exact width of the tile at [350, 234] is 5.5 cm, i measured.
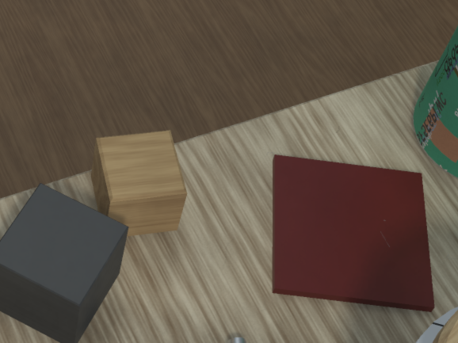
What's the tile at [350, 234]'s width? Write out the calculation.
True size = 5.5 cm (your figure)
No estimate is needed, so the answer is 5.5 cm.
